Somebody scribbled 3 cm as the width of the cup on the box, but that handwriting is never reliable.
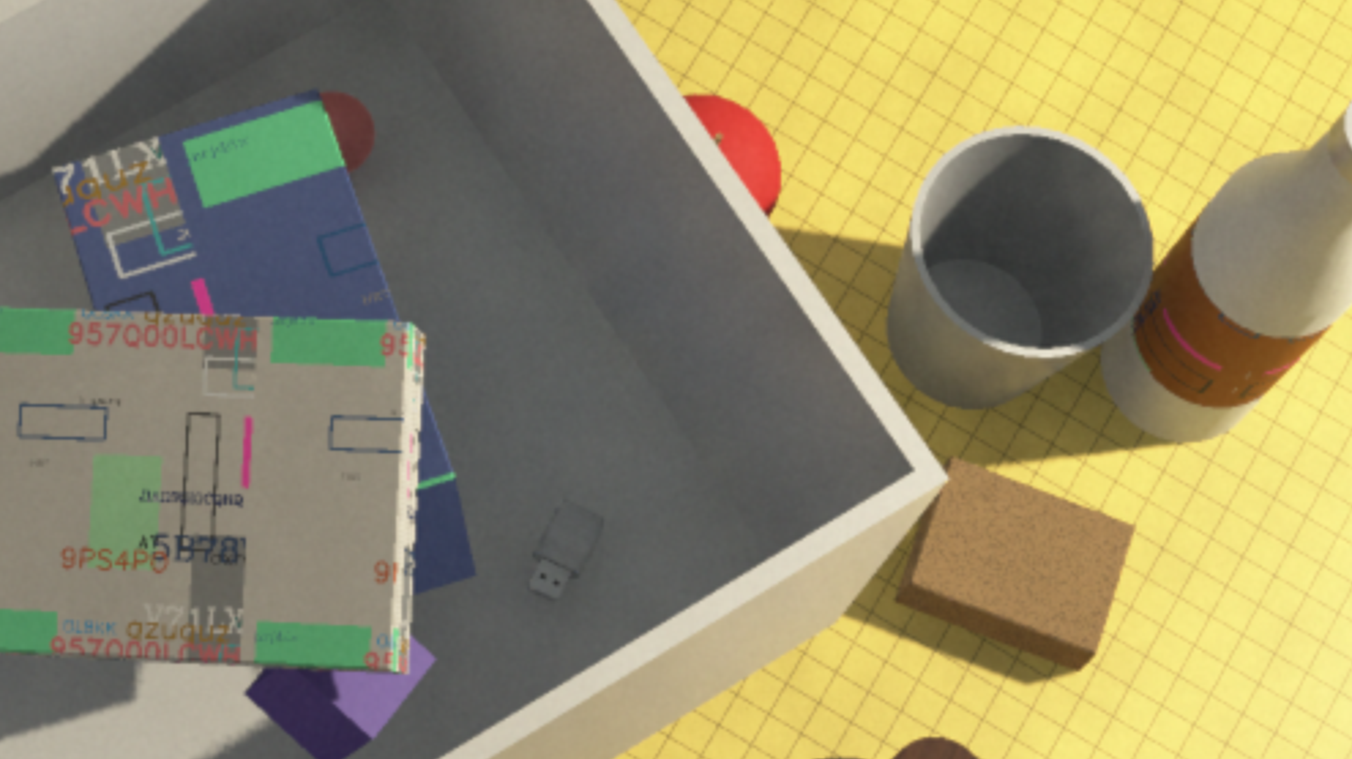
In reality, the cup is 10 cm wide.
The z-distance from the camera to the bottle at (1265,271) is 143 cm.
